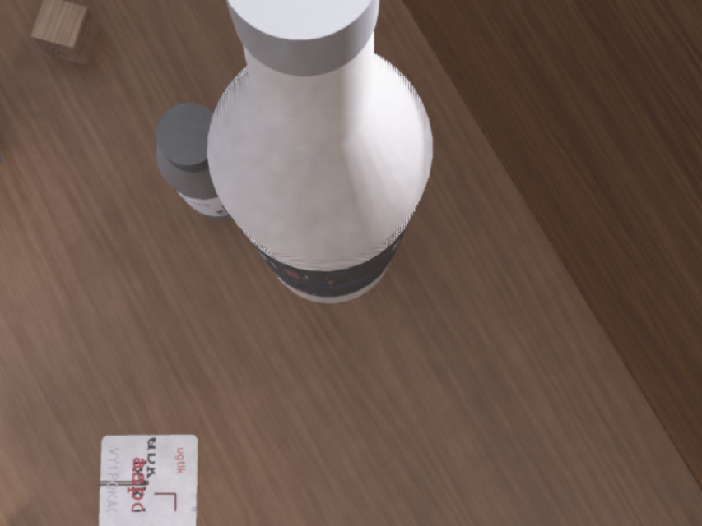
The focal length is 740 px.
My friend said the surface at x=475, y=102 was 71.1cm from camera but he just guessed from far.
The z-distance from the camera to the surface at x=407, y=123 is 22.4cm.
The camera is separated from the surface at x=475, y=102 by 58.3cm.
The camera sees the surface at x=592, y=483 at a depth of 41.5cm.
